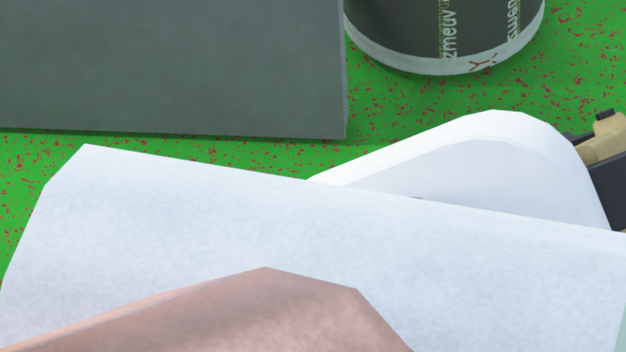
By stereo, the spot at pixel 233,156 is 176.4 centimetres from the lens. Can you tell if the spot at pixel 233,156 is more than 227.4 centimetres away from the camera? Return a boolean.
false

